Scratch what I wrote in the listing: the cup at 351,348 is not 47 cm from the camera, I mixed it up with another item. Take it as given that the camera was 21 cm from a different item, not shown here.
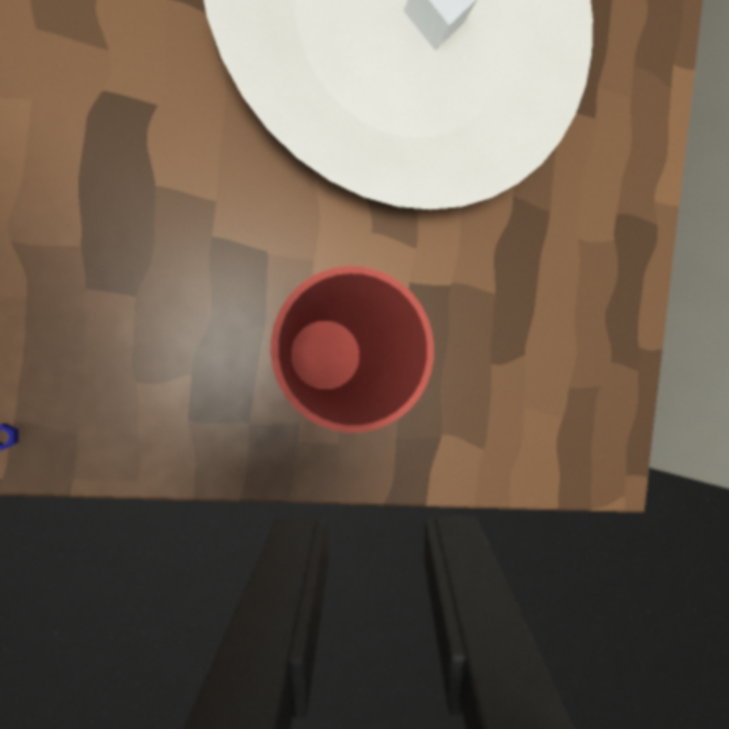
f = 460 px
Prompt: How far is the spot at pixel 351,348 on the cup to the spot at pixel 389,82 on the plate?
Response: I get 17.3 cm.

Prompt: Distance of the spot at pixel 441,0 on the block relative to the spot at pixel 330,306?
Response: It comes to 20.1 cm.

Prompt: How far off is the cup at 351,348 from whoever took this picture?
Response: Approximately 30 cm.

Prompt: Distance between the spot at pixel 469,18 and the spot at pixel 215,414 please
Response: 31 cm or so.

